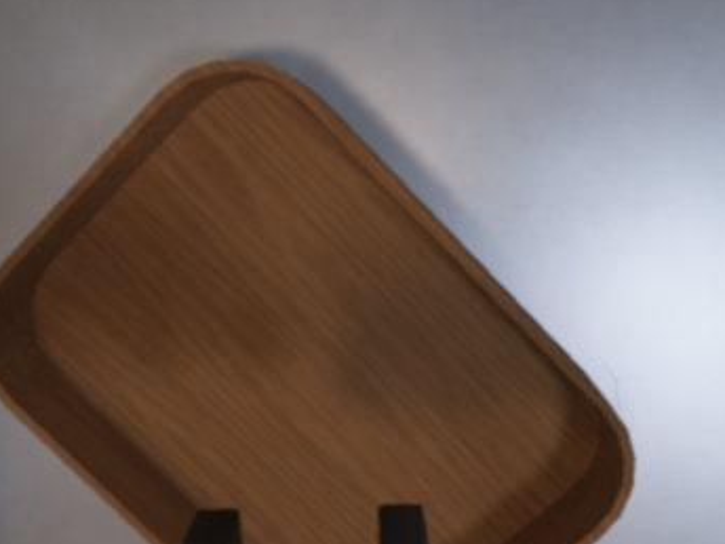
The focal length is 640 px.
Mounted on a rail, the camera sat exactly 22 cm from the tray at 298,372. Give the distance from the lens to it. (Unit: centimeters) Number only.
22
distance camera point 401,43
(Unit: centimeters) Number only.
20.1
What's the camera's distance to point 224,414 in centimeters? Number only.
22.5
